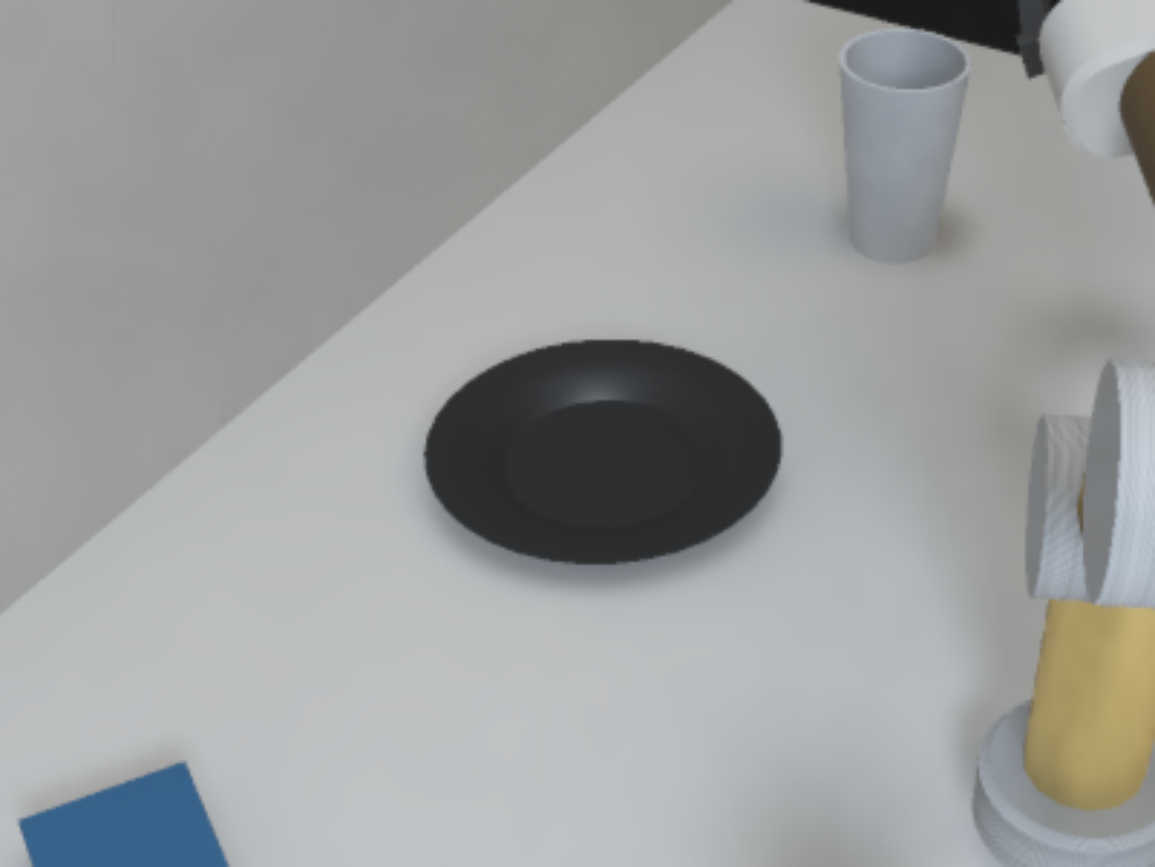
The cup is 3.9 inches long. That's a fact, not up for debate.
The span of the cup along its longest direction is 3.9 inches.
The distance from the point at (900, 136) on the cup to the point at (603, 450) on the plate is 7.5 inches.
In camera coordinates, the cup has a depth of 30.2 inches.
